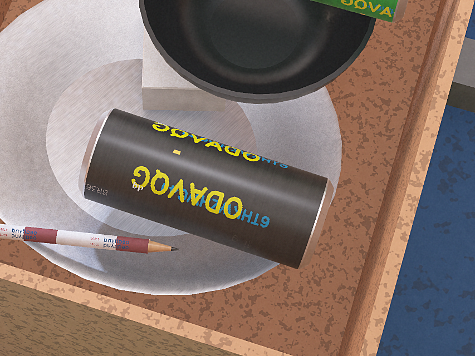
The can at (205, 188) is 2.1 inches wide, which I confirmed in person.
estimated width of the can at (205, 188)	2.1 inches
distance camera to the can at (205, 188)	26.6 inches
